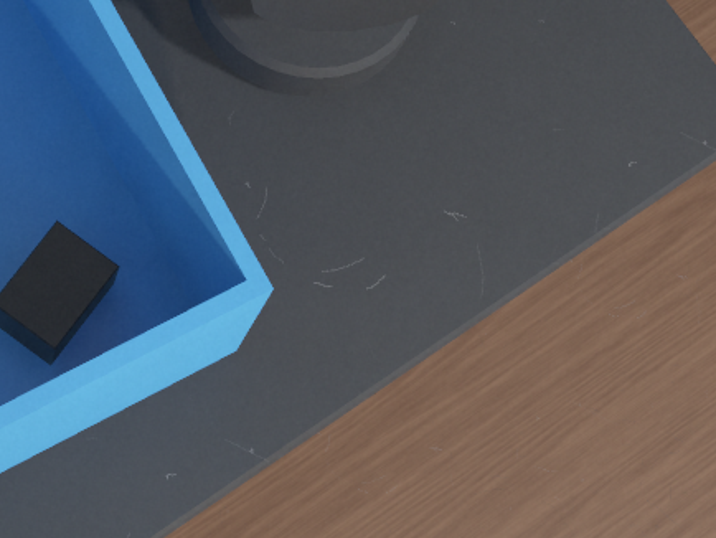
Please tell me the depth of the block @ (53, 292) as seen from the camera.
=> 1097 millimetres
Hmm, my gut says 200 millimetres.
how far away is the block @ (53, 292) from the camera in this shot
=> 1097 millimetres
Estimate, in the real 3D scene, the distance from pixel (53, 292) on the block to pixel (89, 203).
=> 68 millimetres
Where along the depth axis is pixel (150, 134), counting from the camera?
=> 1064 millimetres
